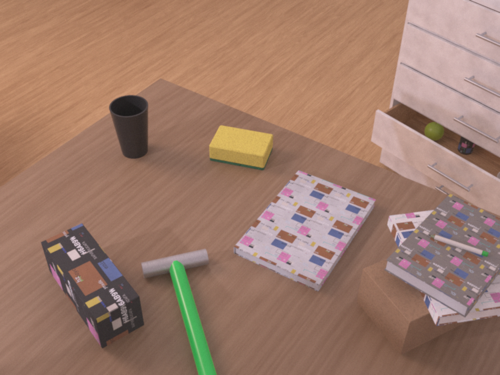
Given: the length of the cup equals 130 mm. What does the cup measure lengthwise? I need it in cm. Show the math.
Physical size = 13.0 cm (given)
There's nothing to calculate: the length is 13.0 cm.
